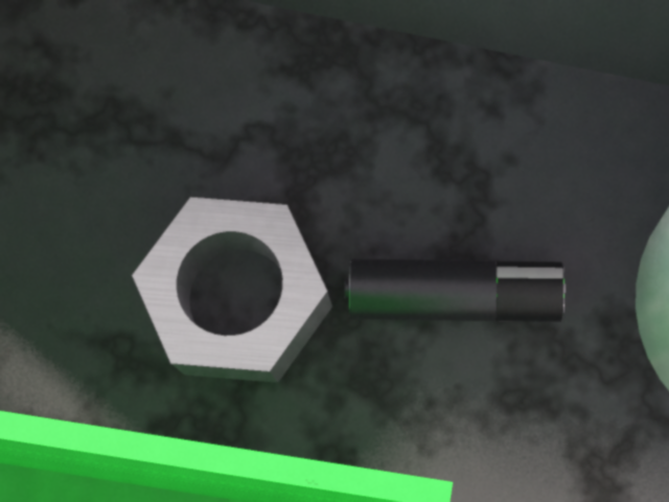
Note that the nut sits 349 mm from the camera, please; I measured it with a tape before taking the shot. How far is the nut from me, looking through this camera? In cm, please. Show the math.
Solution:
Distance ≈ 34.9 cm (from the question)
Answer: 34.9 cm
